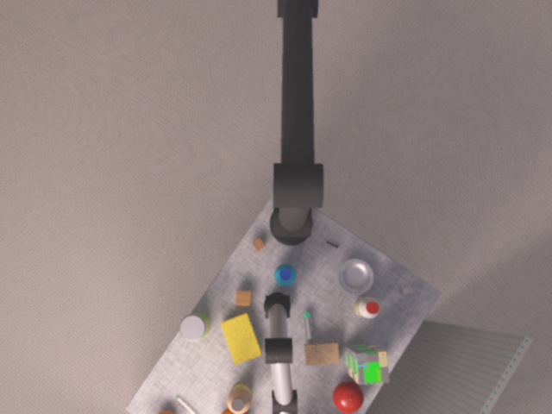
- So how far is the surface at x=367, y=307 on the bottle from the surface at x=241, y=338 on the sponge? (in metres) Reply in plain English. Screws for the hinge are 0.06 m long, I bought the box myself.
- Straight line: 0.34 m.
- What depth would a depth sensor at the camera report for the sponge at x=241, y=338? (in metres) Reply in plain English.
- Its depth is about 1.53 m.
